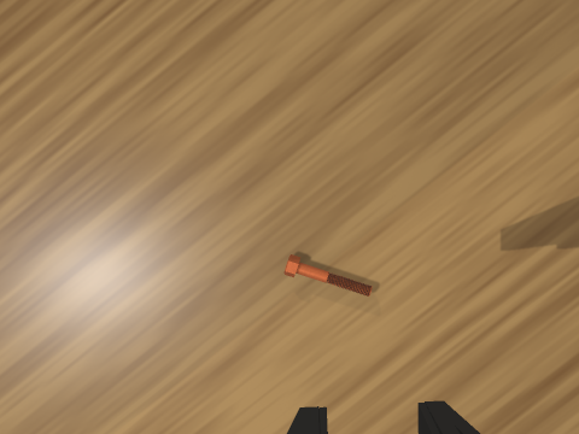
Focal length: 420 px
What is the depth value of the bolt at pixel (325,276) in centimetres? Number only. 20.7
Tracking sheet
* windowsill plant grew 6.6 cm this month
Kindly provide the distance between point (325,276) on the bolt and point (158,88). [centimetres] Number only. 12.5
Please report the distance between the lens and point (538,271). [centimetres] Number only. 20.5
